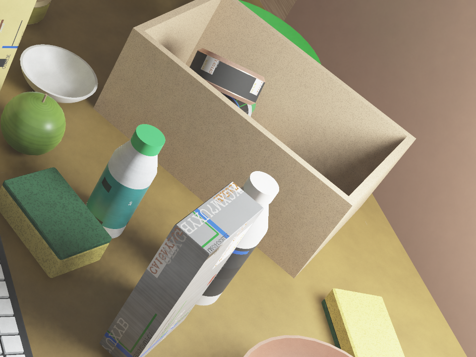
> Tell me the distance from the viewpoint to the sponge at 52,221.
86.5 centimetres
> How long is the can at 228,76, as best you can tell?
8.4 centimetres
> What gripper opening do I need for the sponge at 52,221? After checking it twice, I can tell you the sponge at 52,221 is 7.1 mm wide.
I think there's been a mix-up: it looks like 7.1 centimetres, not 7.1 mm.
